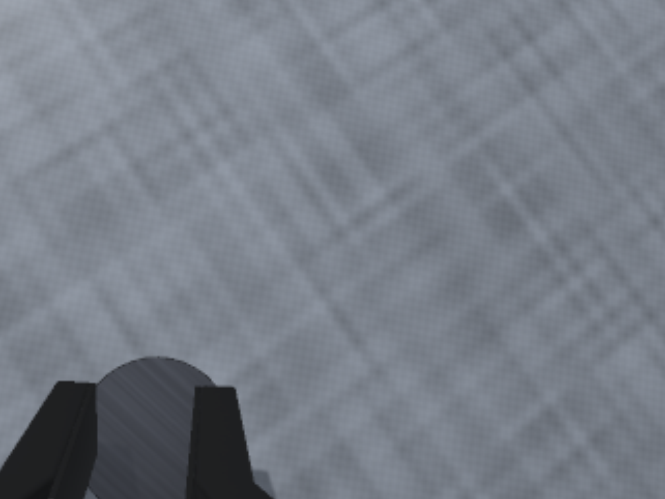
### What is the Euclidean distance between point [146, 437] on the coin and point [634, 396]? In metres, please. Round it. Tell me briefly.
roughly 0.08 metres

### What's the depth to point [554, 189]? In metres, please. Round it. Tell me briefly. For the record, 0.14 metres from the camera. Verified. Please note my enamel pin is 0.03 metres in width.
It's 0.14 metres away.

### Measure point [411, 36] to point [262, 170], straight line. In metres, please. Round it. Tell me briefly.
Straight line: 0.04 metres.

